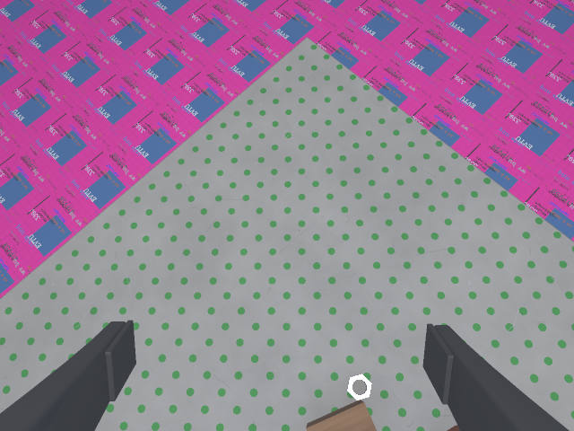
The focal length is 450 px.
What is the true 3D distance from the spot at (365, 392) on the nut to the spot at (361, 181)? 0.205 metres.
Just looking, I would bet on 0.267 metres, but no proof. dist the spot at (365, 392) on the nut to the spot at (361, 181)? 0.205 metres.
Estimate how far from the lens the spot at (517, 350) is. 0.405 metres.
